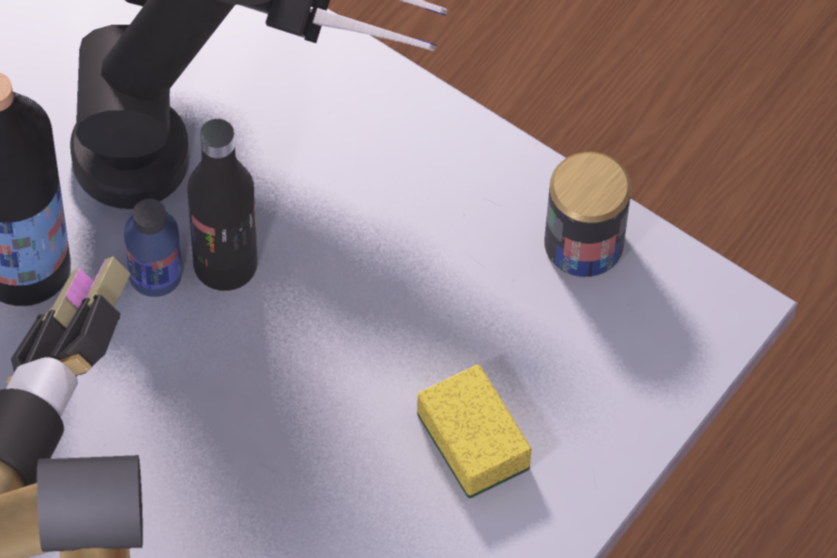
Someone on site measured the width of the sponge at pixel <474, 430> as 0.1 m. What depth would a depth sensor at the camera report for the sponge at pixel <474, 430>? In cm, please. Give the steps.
Real size = 10.0 cm (given)
Opposite edges: (440, 451), (507, 410)
Size in pixels = √((507 - 440)² + (451 - 410)²) = 79 px
Focal length ≈ 3600 px
Distance from the camera = focal length × real size / size in pixels = 3600 × 10.0 / 79 = 455.7 cm
